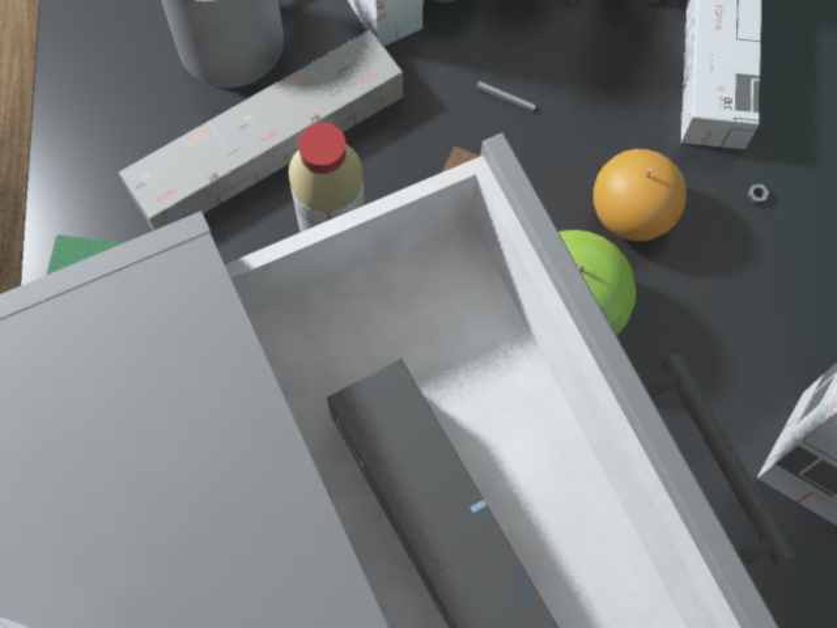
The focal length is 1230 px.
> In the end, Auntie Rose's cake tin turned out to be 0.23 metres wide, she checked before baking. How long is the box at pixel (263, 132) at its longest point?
0.214 metres
